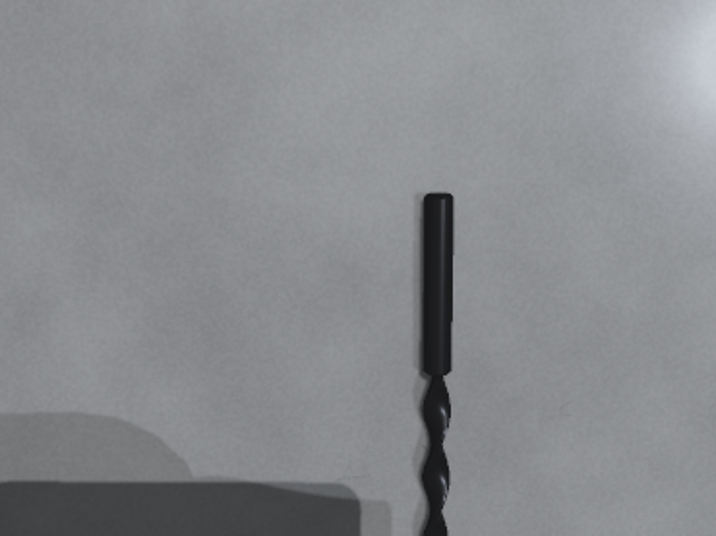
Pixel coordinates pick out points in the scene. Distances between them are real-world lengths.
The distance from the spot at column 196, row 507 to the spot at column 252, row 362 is 0.03 metres.
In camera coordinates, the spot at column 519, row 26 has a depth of 0.17 metres.
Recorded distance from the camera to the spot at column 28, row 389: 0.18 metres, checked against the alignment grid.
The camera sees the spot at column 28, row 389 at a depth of 0.18 metres.
